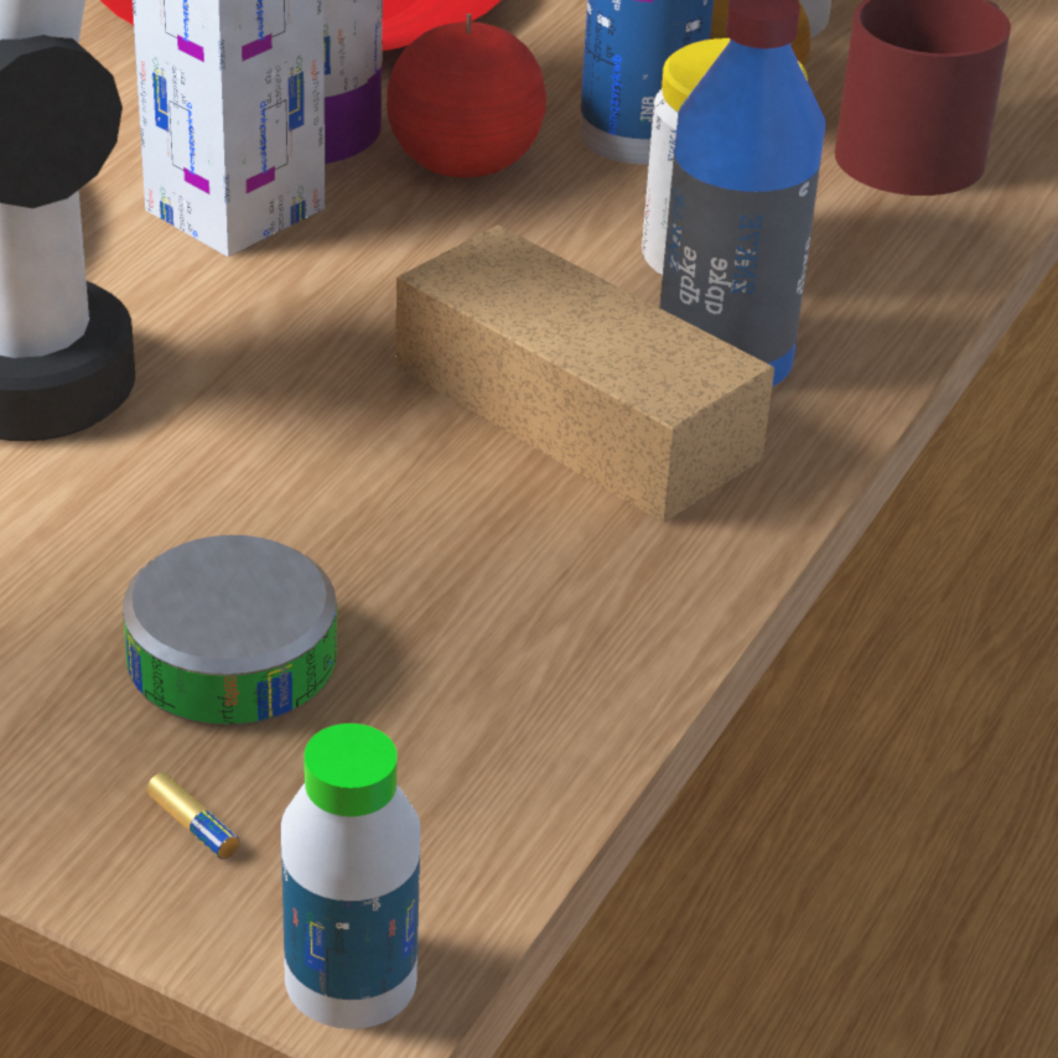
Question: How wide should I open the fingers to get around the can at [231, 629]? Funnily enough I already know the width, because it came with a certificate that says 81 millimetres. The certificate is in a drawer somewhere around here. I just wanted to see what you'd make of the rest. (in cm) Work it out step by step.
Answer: Actual span ≈ 8.1 cm (as stated)
So the width is 8.1 cm.
